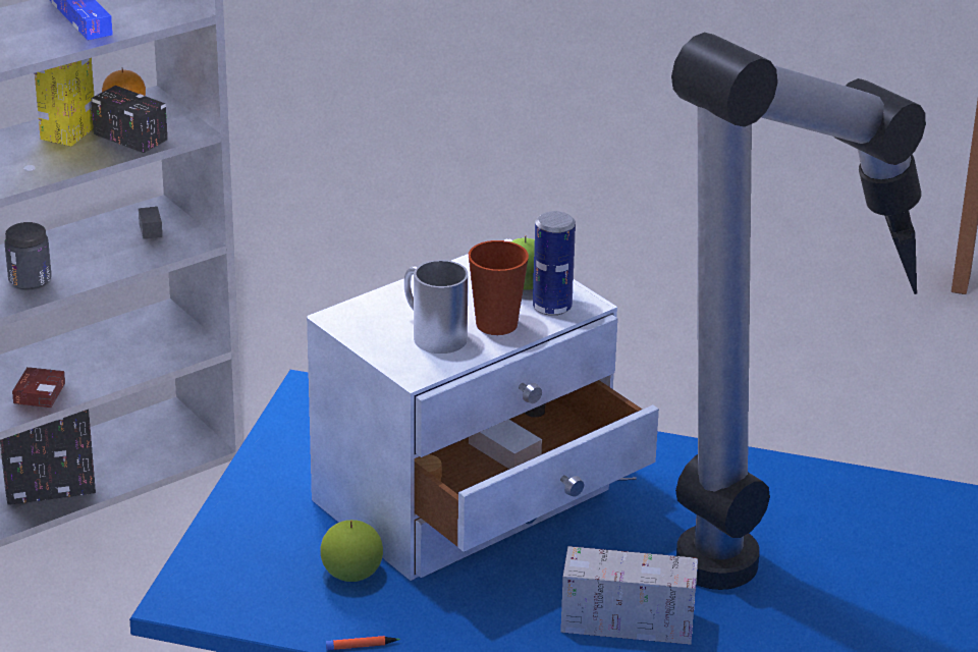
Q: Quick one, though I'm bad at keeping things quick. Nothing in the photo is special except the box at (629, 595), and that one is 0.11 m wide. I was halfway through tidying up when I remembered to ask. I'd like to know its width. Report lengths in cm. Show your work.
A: Real span = 11.0 cm (as stated)
There's nothing to calculate: the width is 11.0 cm.
